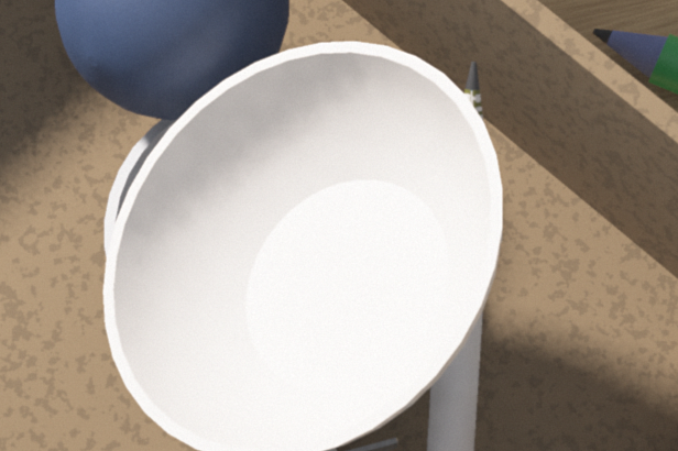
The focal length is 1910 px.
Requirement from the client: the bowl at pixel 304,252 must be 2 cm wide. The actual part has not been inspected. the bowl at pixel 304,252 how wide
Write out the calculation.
Depth ≈ 48.5 cm
Edge pixels: (145, 411), (463, 94)
Size in the image = √((463 − 145)² + (411 − 94)²) = 449 px
True size = depth × size in the image / focal length = 48.5 × 449 / 1910 = 11.4 cm
